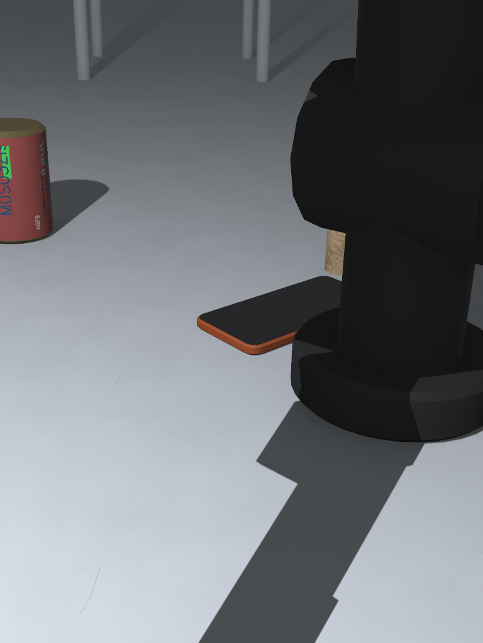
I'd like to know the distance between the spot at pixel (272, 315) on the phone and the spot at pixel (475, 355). 173 mm
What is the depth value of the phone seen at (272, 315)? 651 mm
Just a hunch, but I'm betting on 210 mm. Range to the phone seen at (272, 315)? 651 mm
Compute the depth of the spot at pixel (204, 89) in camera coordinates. 1672 mm
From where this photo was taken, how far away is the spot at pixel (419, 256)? 481 mm
